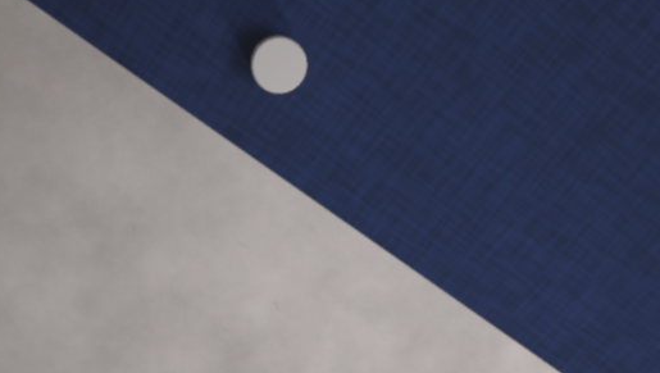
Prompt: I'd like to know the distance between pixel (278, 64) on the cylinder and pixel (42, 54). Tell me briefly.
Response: The distance is about 11.6 centimetres.

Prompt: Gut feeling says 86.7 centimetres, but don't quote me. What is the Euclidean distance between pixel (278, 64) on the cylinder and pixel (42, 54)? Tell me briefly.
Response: approx 11.6 centimetres

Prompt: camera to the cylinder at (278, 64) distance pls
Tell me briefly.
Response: That's 29.8 centimetres.

